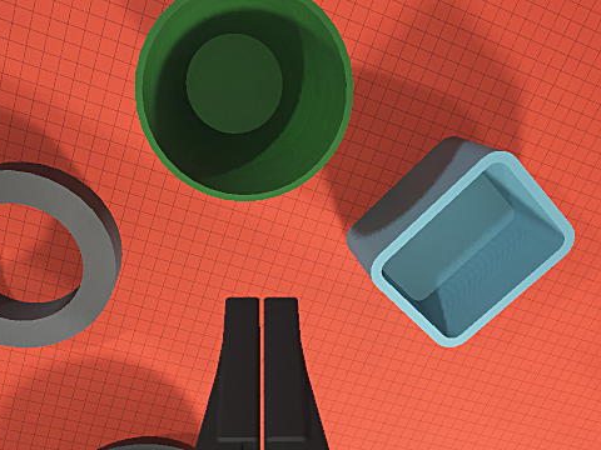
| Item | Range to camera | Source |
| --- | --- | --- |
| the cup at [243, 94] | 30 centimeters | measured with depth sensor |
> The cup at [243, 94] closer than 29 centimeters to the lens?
no
